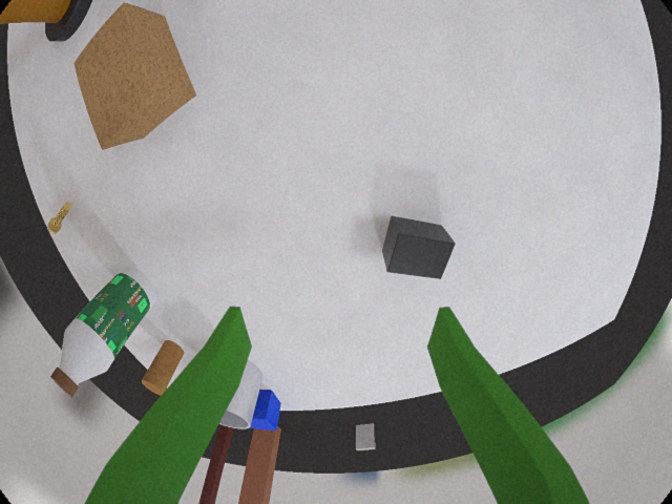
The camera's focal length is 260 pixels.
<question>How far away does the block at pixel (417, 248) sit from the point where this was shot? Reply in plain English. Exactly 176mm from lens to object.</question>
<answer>According to the information above, 176mm.</answer>
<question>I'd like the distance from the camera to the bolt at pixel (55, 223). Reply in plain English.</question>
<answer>That's 193mm.</answer>
